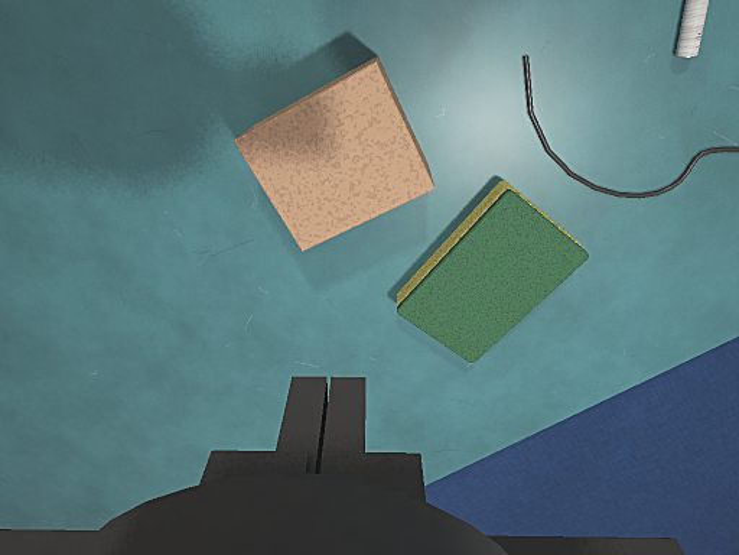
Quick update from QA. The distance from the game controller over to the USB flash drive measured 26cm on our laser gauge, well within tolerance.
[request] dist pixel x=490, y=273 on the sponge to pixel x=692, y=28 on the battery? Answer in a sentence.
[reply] Pixel x=490, y=273 on the sponge and pixel x=692, y=28 on the battery are 16.9cm apart.
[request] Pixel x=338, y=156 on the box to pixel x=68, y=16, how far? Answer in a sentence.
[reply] The distance from pixel x=338, y=156 on the box to pixel x=68, y=16 is 17.7cm.
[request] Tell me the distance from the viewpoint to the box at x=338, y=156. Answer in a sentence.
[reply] The box at x=338, y=156 sits 25.8cm from the camera.
